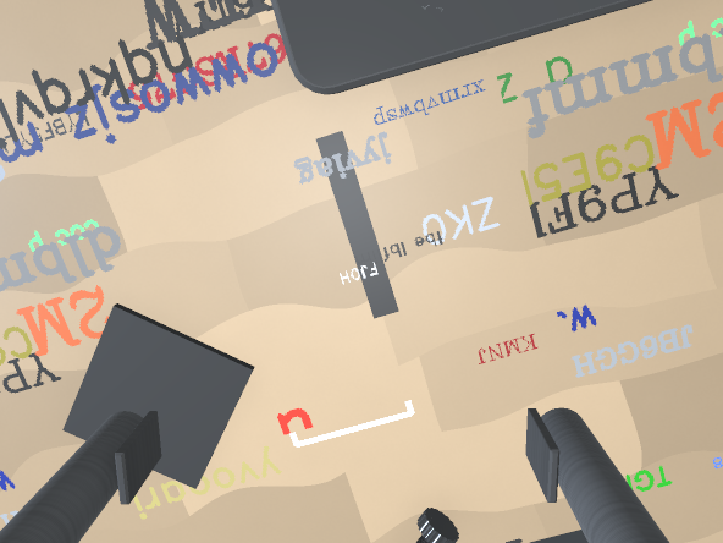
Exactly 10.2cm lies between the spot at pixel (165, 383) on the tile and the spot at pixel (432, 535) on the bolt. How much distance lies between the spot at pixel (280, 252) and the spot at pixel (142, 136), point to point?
~5.5cm
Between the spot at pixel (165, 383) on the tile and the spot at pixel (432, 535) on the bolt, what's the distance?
10.2cm
